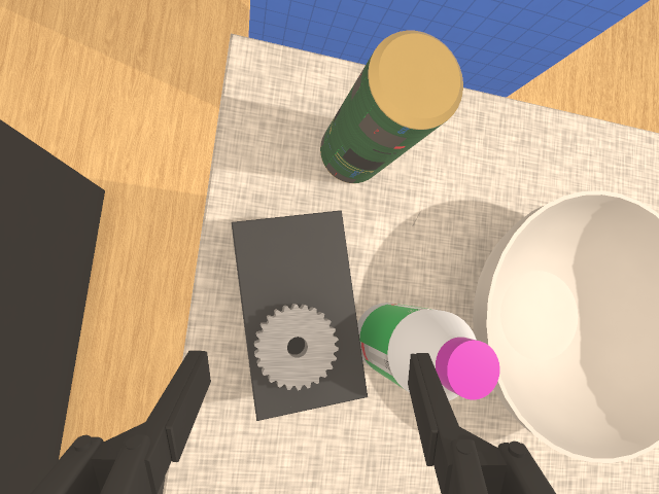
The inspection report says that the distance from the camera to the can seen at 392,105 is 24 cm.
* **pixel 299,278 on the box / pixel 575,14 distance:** 79.1 cm
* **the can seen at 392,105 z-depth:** 24 cm
